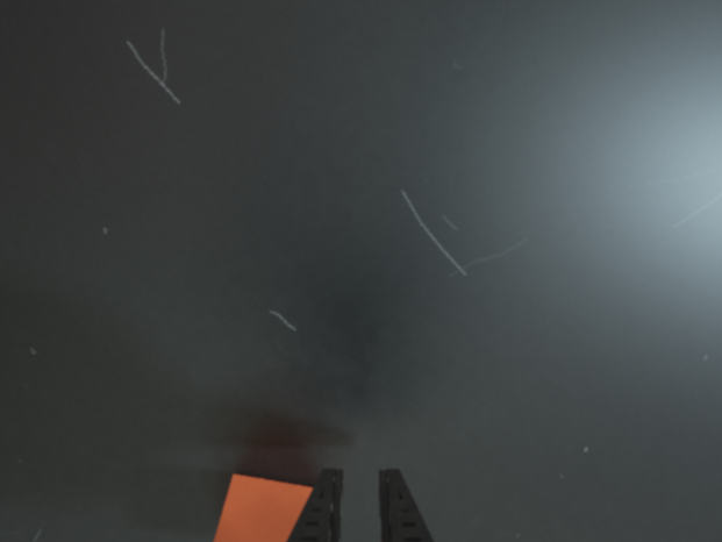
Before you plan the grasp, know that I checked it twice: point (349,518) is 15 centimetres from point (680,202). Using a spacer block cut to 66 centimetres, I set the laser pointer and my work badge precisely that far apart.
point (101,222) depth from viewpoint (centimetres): 12
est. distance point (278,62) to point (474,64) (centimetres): 5
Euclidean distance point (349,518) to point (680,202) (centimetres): 15
